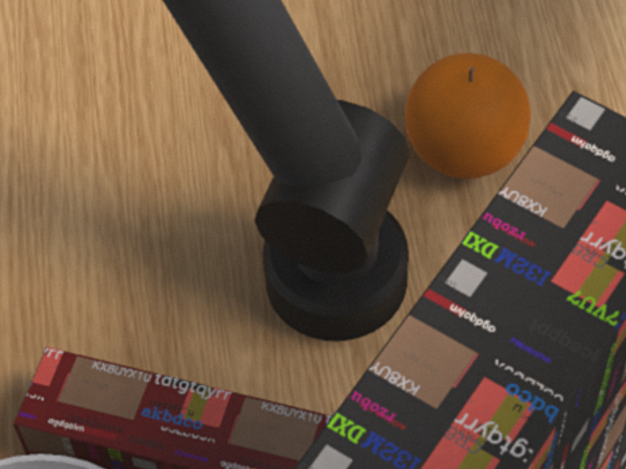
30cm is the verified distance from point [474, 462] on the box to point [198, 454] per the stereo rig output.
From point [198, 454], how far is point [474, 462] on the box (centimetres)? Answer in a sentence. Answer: It comes to 30cm.
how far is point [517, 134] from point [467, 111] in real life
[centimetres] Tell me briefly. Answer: Straight line: 3cm.
